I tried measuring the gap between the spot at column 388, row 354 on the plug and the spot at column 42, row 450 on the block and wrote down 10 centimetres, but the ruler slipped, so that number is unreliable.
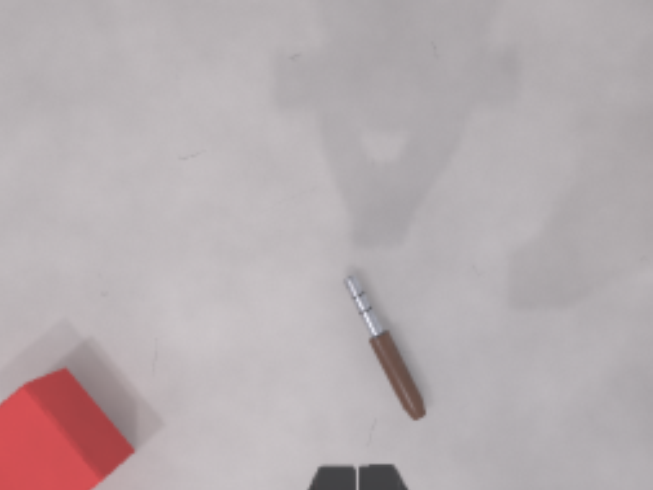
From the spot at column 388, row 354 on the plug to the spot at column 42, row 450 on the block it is 15 centimetres.
